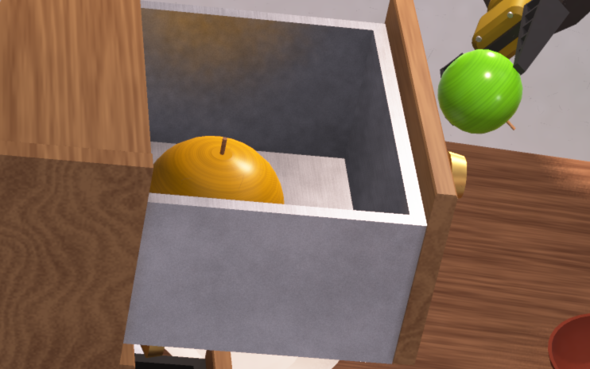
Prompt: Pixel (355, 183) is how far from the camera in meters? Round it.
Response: 1.5 meters

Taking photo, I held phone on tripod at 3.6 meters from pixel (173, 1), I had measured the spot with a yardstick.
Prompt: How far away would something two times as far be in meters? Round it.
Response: 7.2 meters

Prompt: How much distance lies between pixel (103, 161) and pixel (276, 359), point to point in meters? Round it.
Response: 0.7 meters

